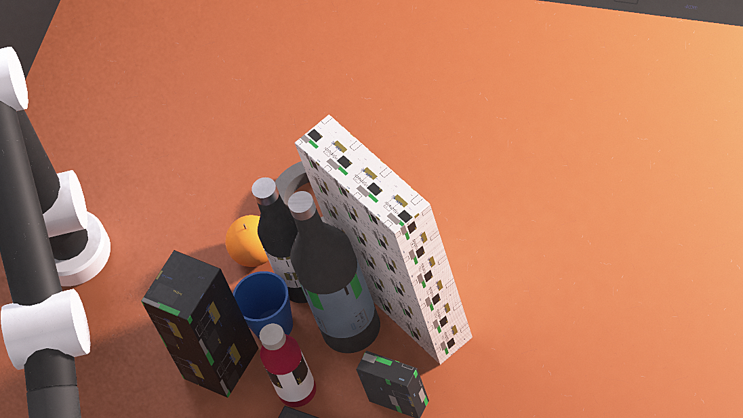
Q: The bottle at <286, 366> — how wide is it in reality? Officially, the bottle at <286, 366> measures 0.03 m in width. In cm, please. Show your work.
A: Physical size: about 3.0 cm, as given
So the width is 3.0 cm.
